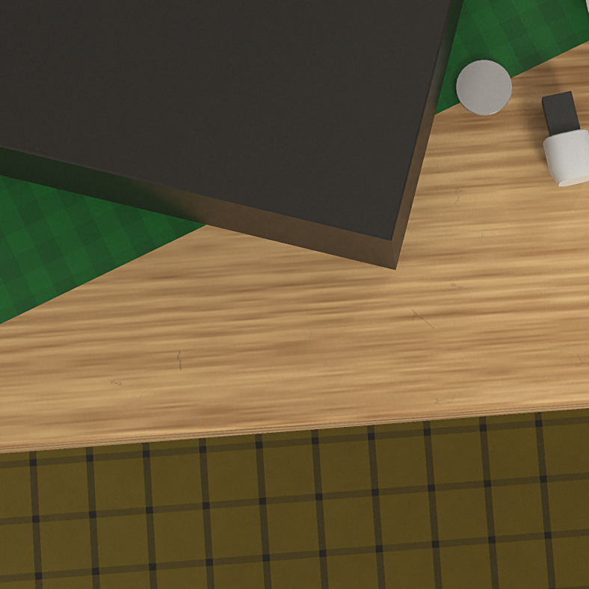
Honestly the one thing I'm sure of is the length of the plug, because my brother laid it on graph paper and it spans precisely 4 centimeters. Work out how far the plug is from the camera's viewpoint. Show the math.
Physical size ≈ 4.0 cm (from the question)
Opposite edges: (555, 94), (576, 183)
Size in pixels = √((576 − 555)² + (183 − 94)²) = 91 px
Focal length ≈ 2260 px
Depth = focal length × physical size ÷ size in pixels = 2260 × 4.0 ÷ 91 = 99.3 cm
